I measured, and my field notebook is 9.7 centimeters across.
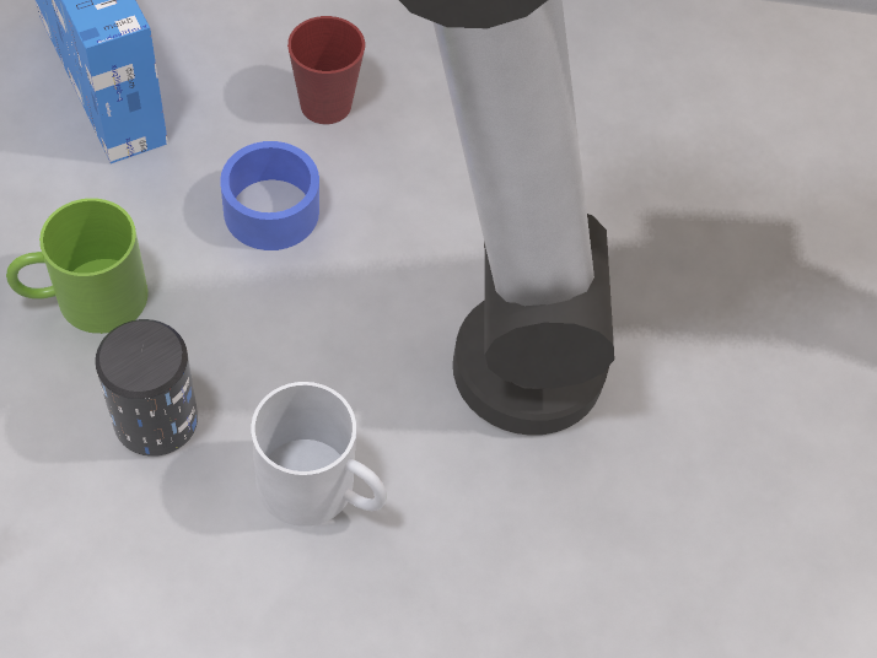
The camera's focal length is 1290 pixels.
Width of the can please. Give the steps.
Distance ~ 103.0 cm
Edges: (104, 395), (190, 380)
Apparent size = sqrt((190 - 104)**2 + (395 - 380)**2) = 87 px
Real size = distance * apparent size / focal length = 103.0 * 87 / 1290 = 6.9 cm
